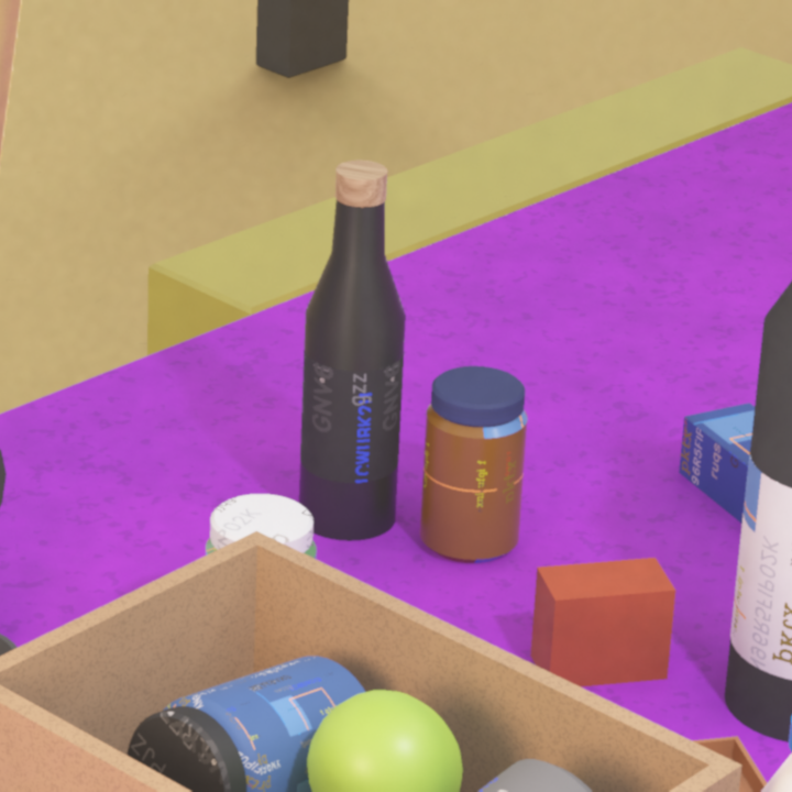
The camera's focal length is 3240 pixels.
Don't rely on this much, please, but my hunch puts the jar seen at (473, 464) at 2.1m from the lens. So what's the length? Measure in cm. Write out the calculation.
Depth: about 193.7 cm
Opposite edges: (468, 562), (479, 366)
Size in pixels = sqrt((479 - 468)^2 + (562 - 366)^2) = 196 px
True size = depth * size in pixels / focal length = 193.7 * 196 / 3240 = 11.7 cm
